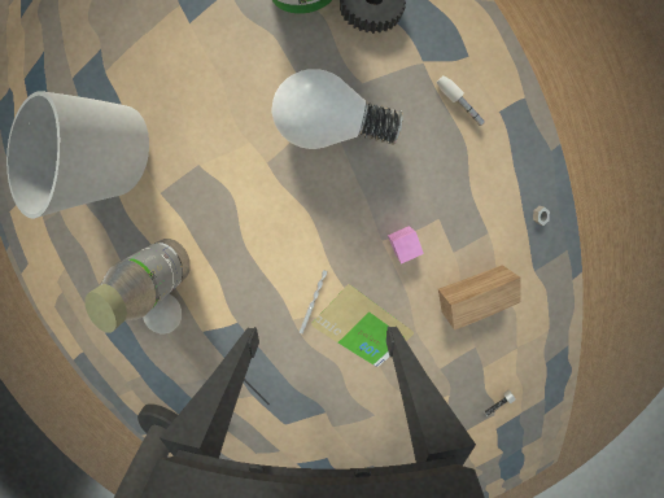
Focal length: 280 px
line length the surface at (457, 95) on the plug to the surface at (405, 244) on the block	13 cm
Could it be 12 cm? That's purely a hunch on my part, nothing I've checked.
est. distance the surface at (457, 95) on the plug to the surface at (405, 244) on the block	13 cm
